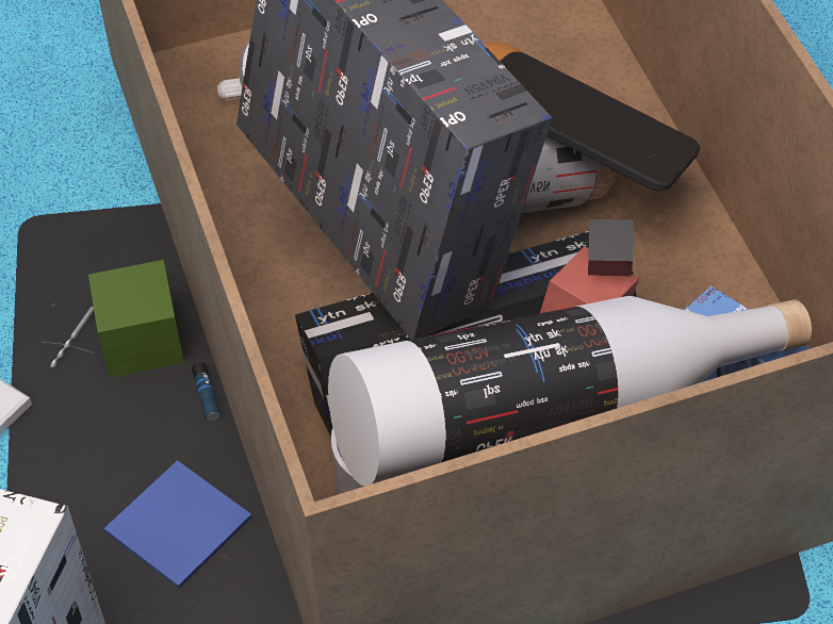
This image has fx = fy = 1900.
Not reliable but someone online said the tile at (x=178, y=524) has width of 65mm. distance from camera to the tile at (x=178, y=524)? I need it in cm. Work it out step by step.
Real span ≈ 6.7 cm
Edges: (141, 559), (213, 487)
Span in pixels = √((213 − 141)² + (559 − 487)²) = 102 px
Distance from the camera = focal length × real span ÷ span in pixels = 1900 × 6.7 ÷ 102 = 124.8 cm
